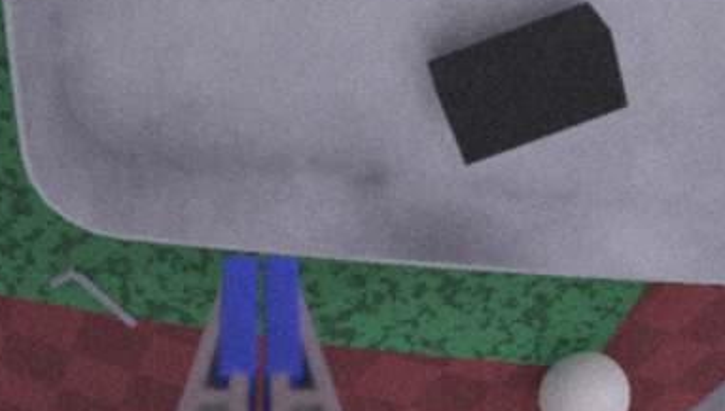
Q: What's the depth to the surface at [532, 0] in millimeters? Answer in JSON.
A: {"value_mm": 211}
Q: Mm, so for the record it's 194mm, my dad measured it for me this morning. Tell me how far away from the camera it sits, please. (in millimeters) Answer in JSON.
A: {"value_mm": 194}
